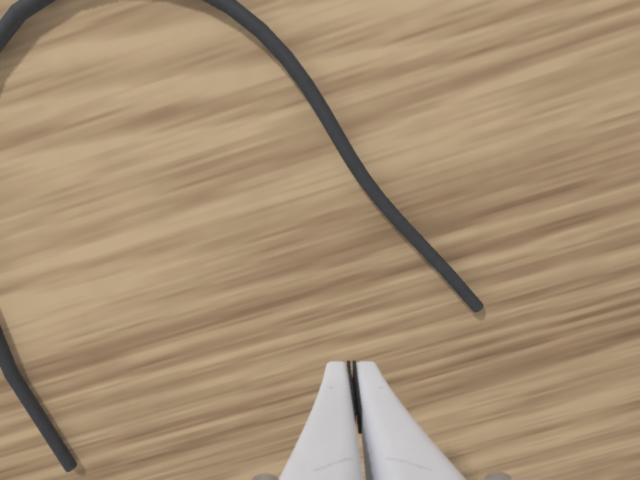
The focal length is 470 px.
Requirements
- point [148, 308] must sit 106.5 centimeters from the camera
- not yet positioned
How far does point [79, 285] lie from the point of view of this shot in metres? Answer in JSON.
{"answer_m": 0.189}
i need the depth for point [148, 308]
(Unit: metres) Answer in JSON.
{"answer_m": 0.193}
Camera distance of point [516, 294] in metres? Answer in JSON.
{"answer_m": 0.198}
